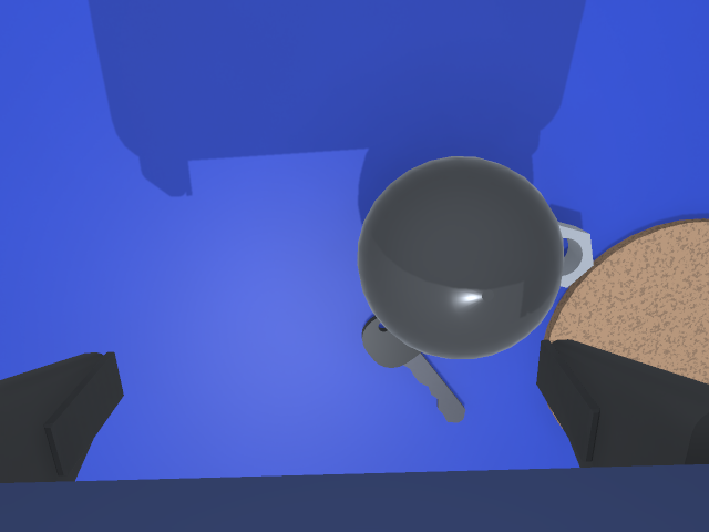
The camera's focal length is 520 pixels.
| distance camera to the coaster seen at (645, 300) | 18.4 cm. |
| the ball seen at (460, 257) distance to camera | 12 cm. |
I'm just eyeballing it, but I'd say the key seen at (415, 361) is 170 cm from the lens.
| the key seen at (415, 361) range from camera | 18.7 cm. |
